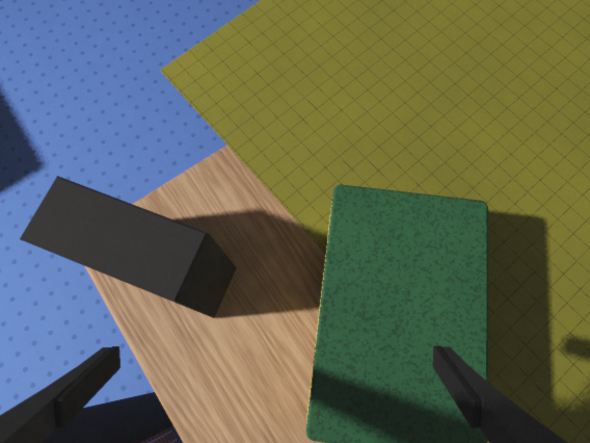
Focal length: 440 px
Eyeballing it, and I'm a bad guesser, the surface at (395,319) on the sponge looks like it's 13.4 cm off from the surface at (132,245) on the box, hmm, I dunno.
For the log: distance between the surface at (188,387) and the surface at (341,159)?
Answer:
approx 13.4 cm
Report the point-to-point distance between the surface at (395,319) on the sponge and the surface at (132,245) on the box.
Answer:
~10.1 cm
